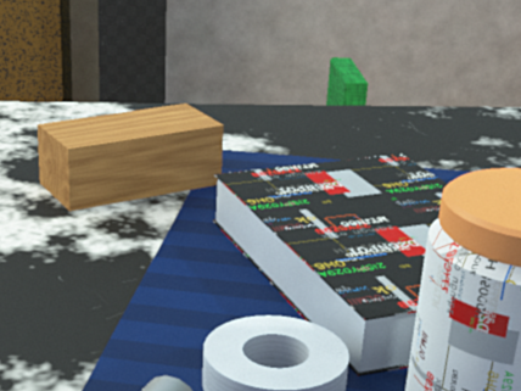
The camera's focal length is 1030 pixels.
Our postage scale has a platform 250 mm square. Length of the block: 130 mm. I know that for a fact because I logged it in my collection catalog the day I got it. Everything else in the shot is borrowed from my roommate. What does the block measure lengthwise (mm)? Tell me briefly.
From what you told me, 130 mm.

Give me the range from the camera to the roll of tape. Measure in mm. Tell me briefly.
476 mm from the camera.

